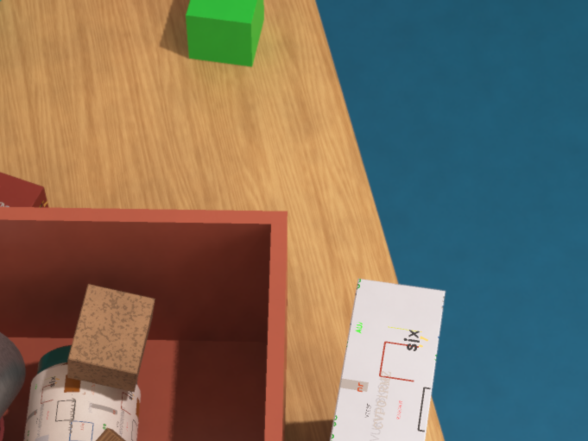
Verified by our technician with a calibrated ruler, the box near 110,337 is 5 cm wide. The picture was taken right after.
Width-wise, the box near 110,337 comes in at 5 cm.
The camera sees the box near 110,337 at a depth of 107.2 cm.
